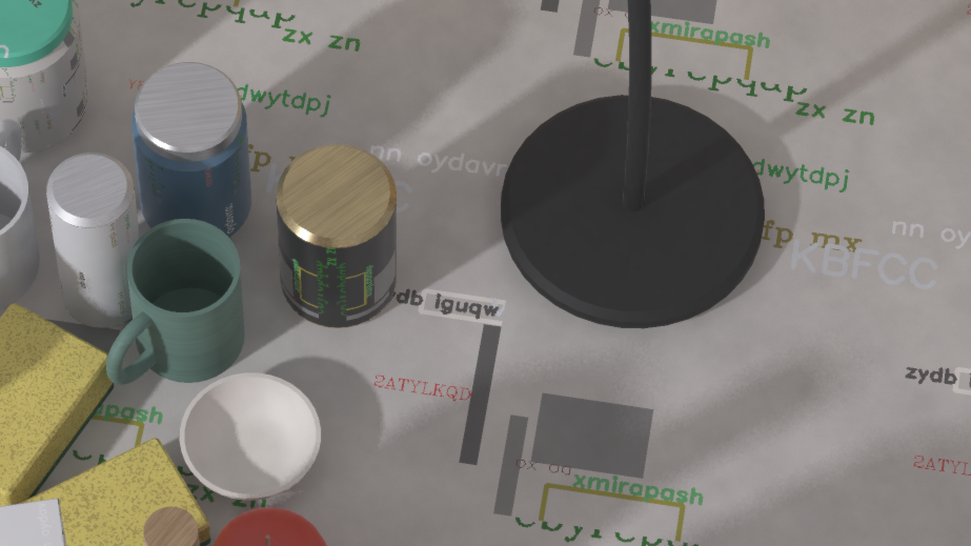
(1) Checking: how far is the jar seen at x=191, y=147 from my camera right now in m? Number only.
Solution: 2.37
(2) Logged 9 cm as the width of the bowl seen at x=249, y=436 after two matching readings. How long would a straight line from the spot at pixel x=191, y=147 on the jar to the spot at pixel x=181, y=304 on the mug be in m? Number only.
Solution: 0.13
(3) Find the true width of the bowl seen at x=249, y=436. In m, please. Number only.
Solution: 0.09
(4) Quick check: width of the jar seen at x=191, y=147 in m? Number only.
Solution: 0.07
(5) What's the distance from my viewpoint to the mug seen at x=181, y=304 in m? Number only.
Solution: 2.56
